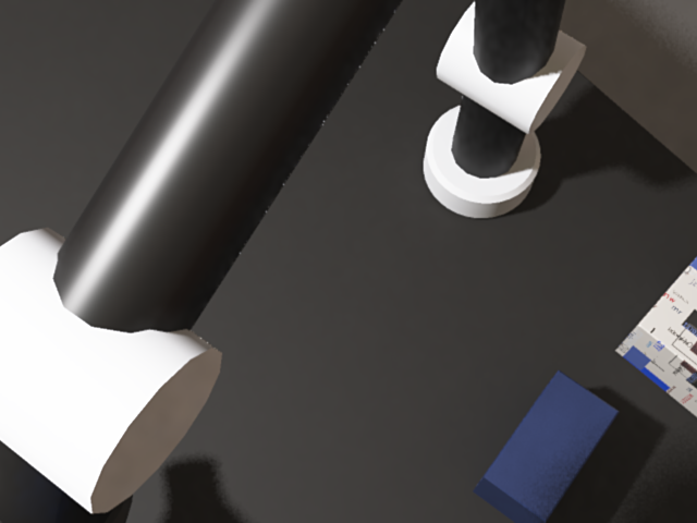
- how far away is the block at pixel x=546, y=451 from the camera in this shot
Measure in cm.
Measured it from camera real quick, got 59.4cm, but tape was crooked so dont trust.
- Relative to the camera, the block at pixel x=546, y=451 sits at a depth of 68.2cm.
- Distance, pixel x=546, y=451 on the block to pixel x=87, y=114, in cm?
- Between pixel x=546, y=451 on the block and pixel x=87, y=114, the distance is 43.8cm.
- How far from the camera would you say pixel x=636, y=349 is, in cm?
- The camera is separated from pixel x=636, y=349 by 74.1cm.
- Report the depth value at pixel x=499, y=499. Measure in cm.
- The camera sees pixel x=499, y=499 at a depth of 69.6cm.
